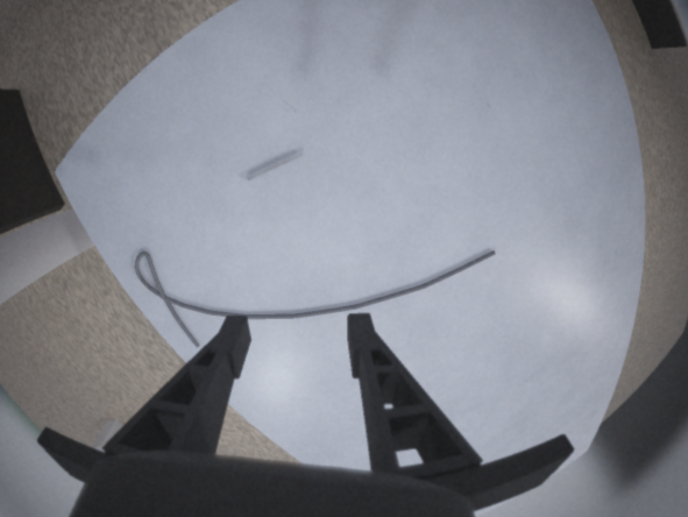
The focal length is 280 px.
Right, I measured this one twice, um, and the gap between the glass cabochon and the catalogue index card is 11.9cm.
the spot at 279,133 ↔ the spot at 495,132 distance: 15.5cm.
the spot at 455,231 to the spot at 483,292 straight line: 6.6cm.
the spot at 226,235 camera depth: 18.7cm.
